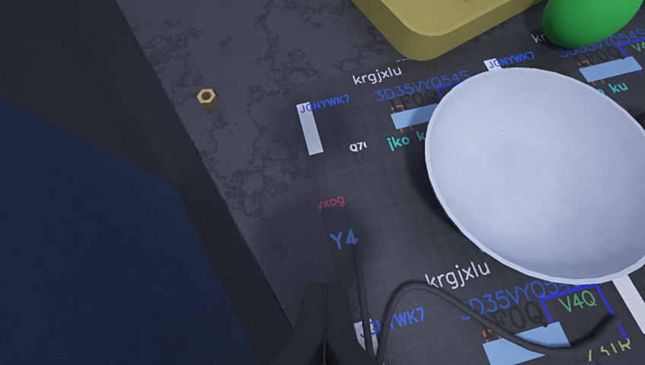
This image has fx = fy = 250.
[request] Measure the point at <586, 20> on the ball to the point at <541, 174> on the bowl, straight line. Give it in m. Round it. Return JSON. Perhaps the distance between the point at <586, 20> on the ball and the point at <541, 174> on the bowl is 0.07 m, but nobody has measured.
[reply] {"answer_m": 0.14}
